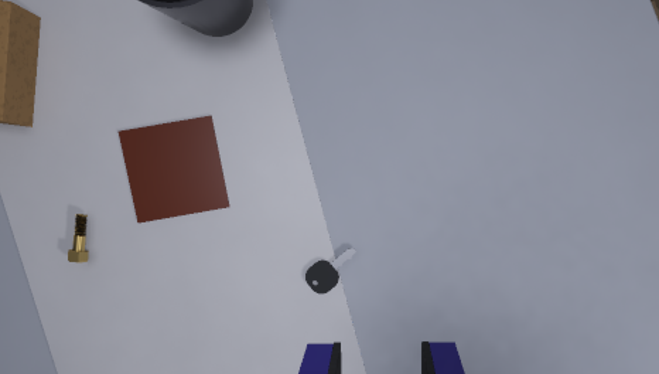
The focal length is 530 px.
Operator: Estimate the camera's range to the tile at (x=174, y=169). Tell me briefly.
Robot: 40.6 centimetres from the camera.
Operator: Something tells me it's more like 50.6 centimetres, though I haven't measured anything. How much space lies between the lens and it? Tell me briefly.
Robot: Somewhere near 40.6 centimetres.
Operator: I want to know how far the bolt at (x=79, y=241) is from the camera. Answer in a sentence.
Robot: The camera is 40.2 centimetres from the bolt at (x=79, y=241).
